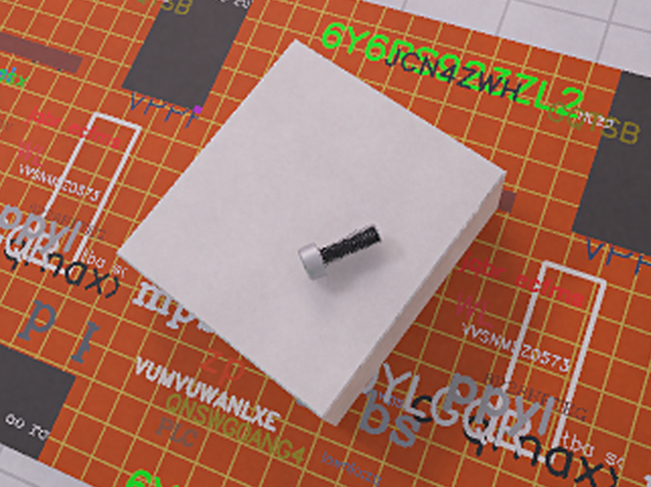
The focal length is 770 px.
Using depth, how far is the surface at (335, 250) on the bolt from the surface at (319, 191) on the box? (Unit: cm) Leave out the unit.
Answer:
2.8
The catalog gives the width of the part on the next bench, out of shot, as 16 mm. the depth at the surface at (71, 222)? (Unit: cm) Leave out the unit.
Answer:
34.2
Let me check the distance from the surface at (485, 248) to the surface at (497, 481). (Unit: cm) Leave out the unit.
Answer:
9
